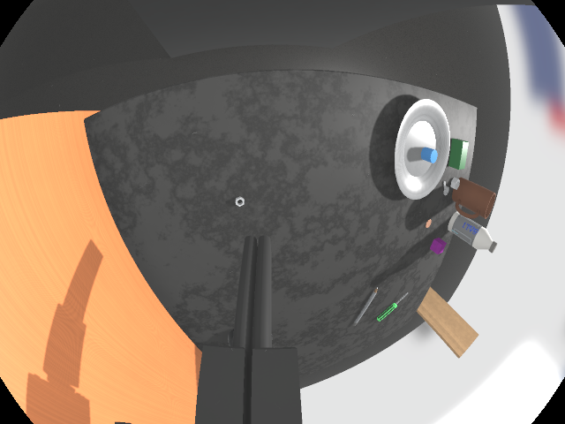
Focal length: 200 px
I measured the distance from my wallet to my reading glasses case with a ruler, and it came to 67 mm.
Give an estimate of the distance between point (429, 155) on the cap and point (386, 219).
About 140 mm.
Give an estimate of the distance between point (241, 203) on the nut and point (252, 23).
Roughly 687 mm in a straight line.
